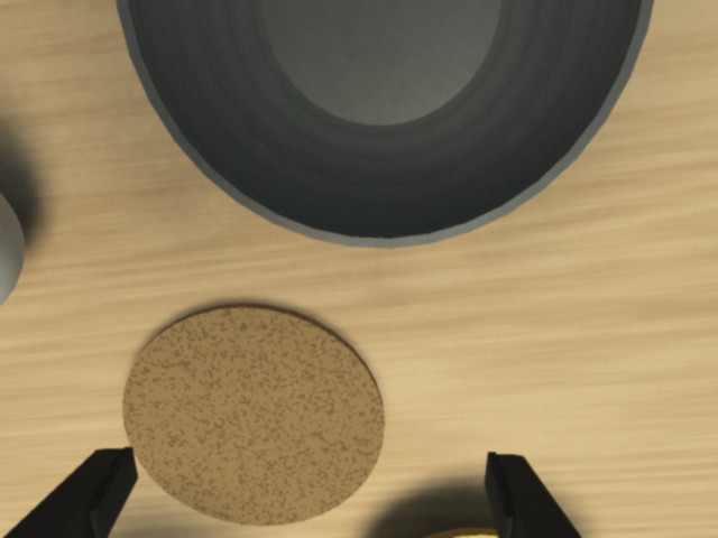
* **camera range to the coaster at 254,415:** 0.22 metres
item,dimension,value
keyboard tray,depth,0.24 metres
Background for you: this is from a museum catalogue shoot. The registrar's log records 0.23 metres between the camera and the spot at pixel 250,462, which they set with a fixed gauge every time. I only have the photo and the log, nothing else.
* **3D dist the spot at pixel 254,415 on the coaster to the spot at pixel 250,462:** 0.023 metres
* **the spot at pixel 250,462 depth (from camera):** 0.23 metres
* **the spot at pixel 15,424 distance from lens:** 0.231 metres
